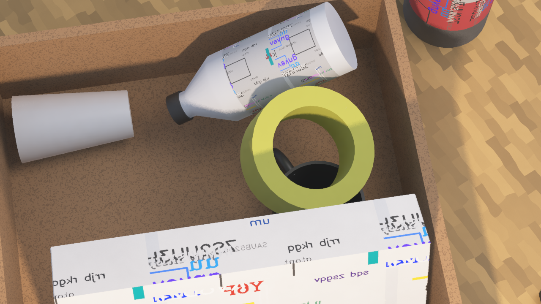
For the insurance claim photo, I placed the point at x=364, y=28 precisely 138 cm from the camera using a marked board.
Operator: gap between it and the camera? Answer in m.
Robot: 1.38 m
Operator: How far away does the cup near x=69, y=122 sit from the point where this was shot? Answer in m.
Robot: approximately 1.32 m
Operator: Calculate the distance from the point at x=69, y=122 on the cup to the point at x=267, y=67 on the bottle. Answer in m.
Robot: approximately 0.21 m
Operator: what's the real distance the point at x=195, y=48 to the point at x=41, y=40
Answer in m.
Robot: approximately 0.16 m
